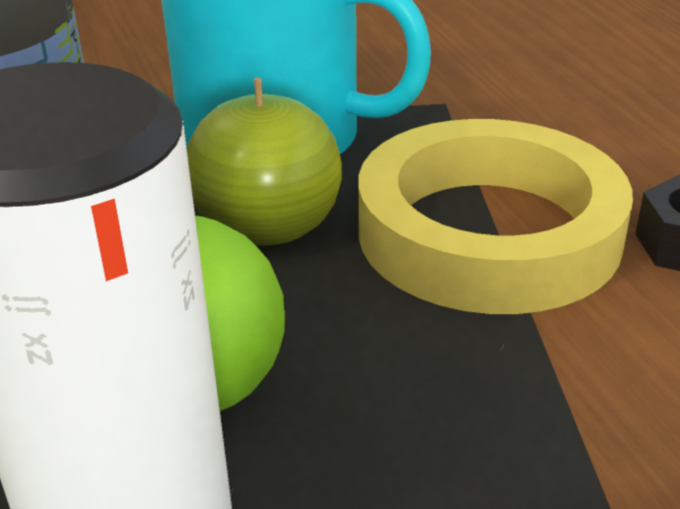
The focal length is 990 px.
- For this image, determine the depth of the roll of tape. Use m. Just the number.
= 0.346
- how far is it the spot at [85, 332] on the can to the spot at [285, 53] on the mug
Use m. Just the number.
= 0.24
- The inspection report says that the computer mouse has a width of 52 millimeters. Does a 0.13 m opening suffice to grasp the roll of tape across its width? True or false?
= True.
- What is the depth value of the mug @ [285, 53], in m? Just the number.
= 0.404
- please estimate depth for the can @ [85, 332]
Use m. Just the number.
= 0.19
